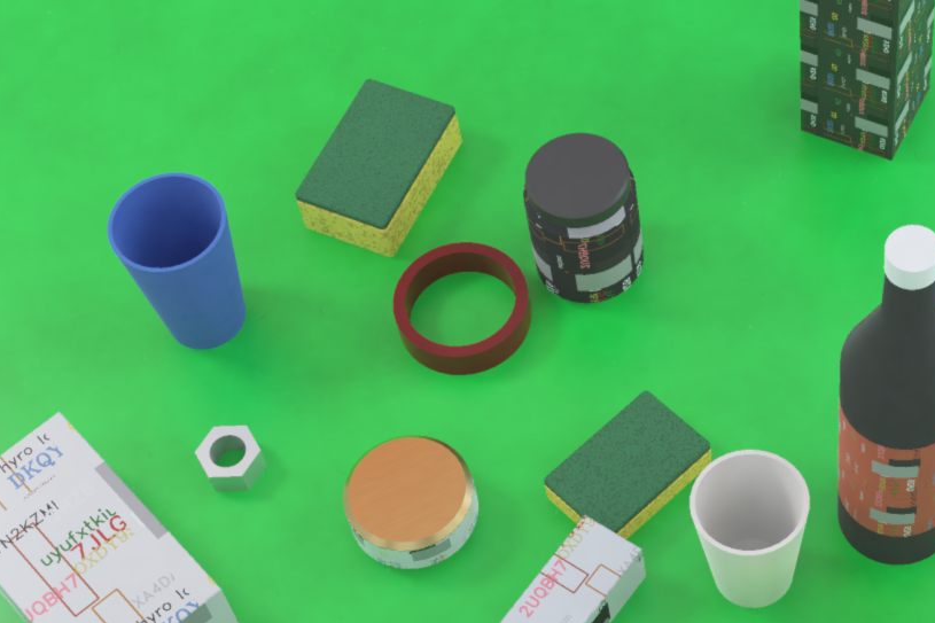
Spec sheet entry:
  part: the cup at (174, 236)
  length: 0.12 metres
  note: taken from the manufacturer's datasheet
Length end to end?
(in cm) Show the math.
Real span ≈ 12.0 cm (from the question)
So the length is 12.0 cm.
